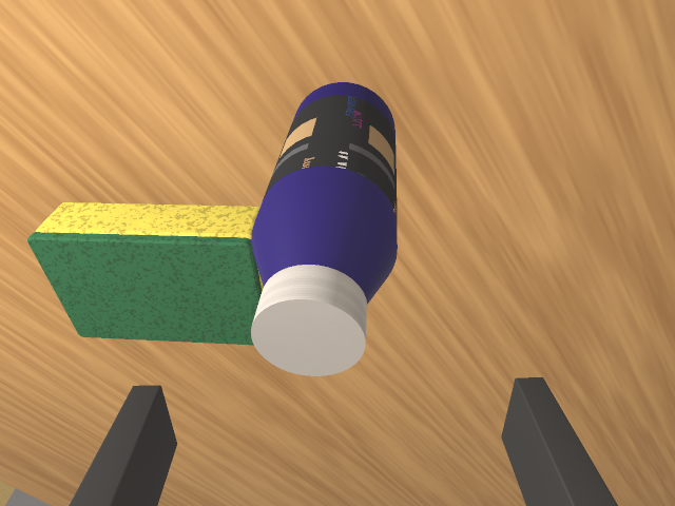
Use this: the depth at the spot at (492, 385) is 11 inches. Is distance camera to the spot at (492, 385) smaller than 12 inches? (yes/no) yes
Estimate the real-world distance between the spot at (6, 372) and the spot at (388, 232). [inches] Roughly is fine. 12 inches
